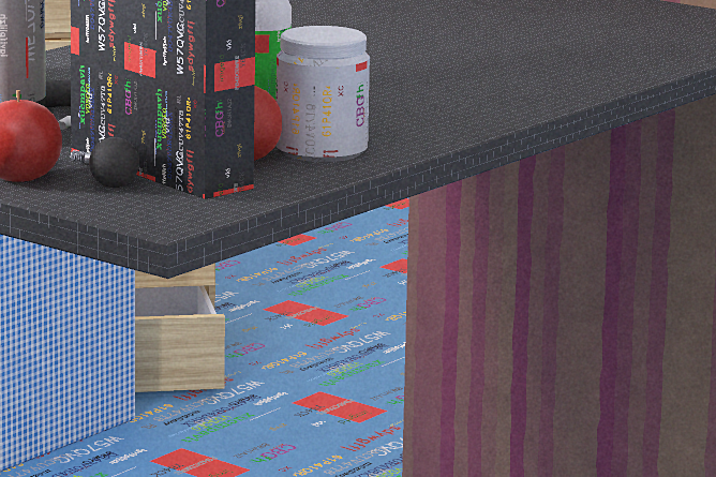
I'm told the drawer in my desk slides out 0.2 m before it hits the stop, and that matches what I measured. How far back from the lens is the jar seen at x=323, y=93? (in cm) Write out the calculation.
Real size ≈ 8.0 cm
Endpoints: (277, 92), (368, 94)
Apparent size = √((368 - 277)² + (94 - 92)²) = 91 px
Focal length ≈ 2760 px
Distance = focal length · real size / apparent size = 2760 · 8.0 / 91 = 242.6 cm
